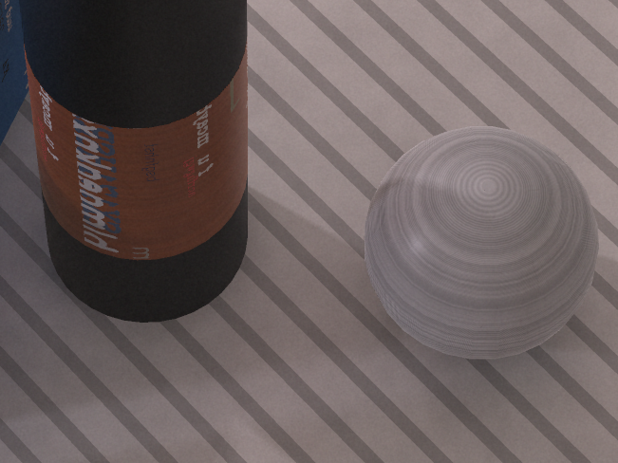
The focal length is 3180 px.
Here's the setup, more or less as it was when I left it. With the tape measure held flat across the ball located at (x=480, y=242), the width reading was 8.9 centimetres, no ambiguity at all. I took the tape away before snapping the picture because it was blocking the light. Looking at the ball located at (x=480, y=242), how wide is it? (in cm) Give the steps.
Real span = 8.9 cm, as given
No estimate is needed, so the answer is 8.9 cm.
